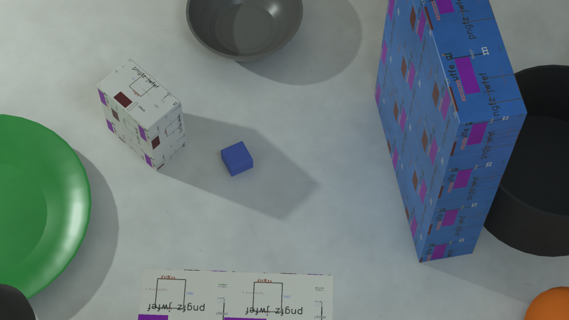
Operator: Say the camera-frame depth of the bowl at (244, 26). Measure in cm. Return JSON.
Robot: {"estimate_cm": 123.2}
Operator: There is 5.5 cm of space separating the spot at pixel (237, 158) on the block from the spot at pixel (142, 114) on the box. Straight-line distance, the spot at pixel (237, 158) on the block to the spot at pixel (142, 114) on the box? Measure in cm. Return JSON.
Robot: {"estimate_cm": 5.5}
